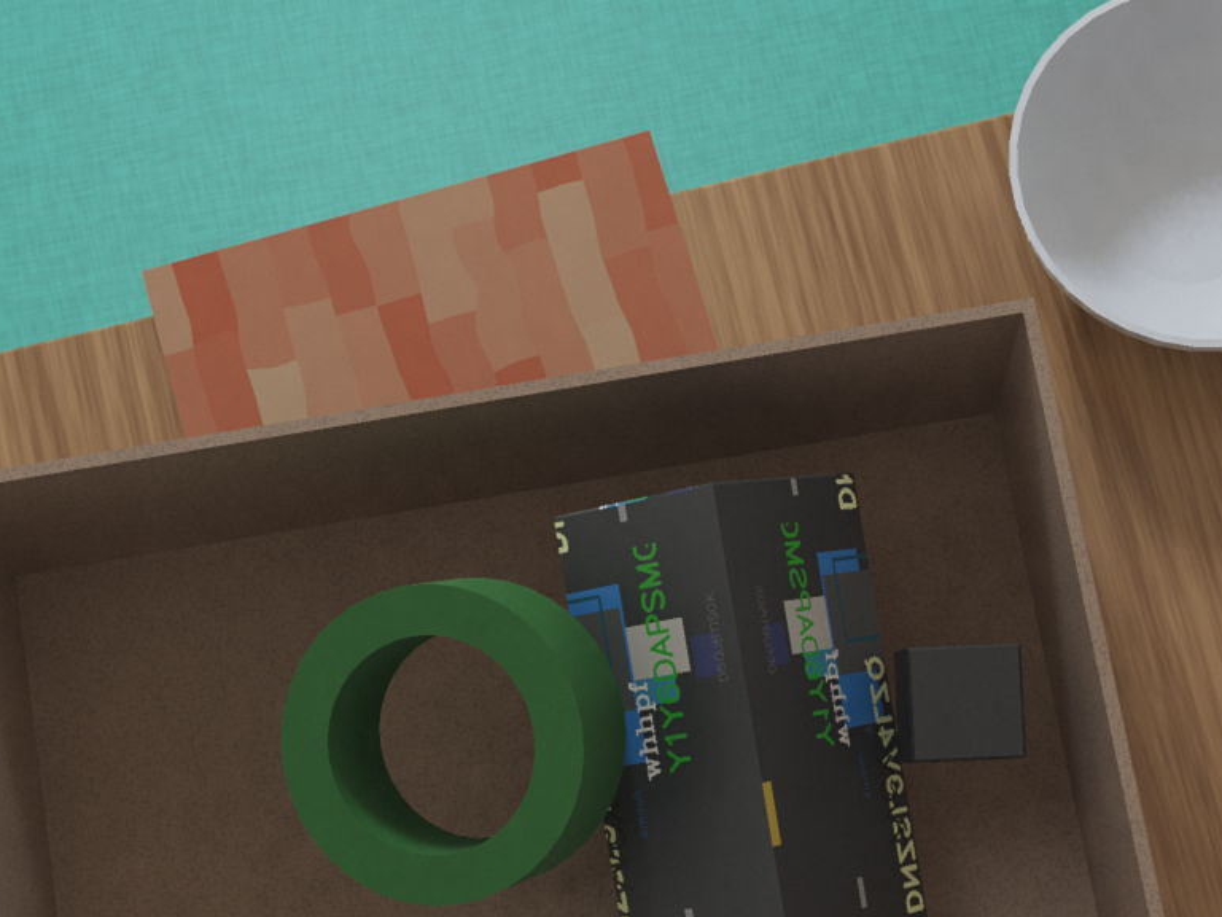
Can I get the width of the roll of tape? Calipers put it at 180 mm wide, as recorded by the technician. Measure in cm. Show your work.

Real size = 18.0 cm (from the question)
So the width is 18.0 cm.
